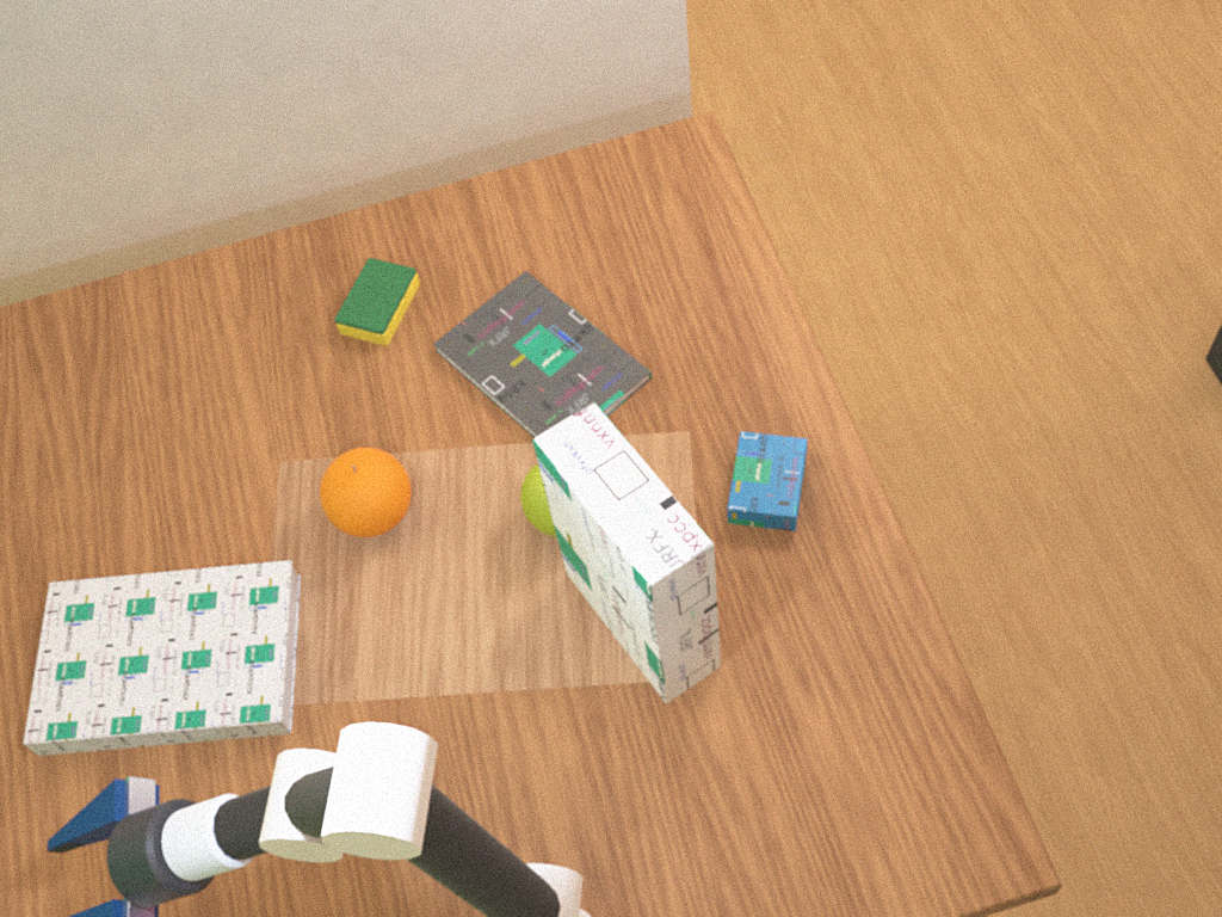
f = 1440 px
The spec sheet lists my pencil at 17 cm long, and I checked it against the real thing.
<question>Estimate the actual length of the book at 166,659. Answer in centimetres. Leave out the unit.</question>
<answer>23.3</answer>
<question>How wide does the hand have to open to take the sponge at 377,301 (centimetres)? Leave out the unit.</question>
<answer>6.2</answer>
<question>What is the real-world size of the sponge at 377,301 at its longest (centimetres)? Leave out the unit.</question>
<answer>8.9</answer>
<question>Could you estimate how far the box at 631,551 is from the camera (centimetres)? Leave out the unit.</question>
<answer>106.2</answer>
